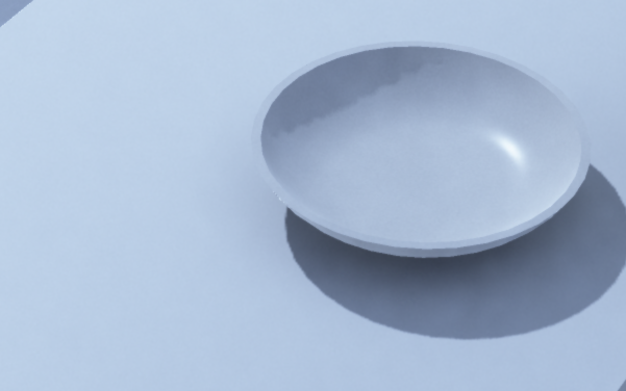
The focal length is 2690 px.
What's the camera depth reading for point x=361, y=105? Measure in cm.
86.3 centimeters
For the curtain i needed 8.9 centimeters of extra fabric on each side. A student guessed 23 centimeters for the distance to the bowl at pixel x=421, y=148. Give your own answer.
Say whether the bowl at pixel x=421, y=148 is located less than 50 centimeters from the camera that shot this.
no
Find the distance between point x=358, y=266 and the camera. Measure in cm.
81.3 centimeters
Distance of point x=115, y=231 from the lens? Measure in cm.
82.5 centimeters
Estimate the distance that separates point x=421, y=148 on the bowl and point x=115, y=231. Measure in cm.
10.2 centimeters
